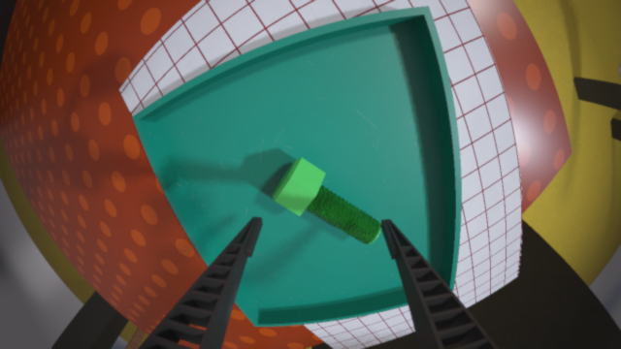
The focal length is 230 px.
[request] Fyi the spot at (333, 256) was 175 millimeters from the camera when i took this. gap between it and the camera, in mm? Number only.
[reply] 175
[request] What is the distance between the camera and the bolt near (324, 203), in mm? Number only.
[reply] 132
